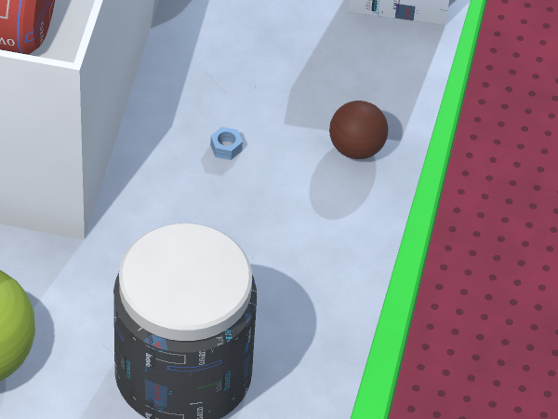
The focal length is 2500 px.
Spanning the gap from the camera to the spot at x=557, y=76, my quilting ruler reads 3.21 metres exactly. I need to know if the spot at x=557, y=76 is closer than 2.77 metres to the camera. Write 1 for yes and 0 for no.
0
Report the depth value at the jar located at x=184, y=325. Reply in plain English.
It's 1.82 metres away.
